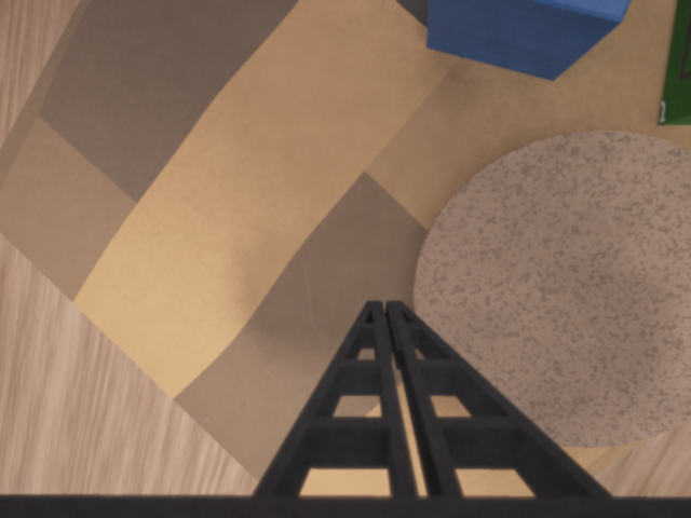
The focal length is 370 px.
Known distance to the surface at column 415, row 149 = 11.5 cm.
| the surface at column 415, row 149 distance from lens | 11.5 cm |
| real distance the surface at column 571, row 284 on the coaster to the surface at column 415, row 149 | 6.2 cm |
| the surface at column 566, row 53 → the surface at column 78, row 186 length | 16.5 cm |
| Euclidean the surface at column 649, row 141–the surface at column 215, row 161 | 13.1 cm |
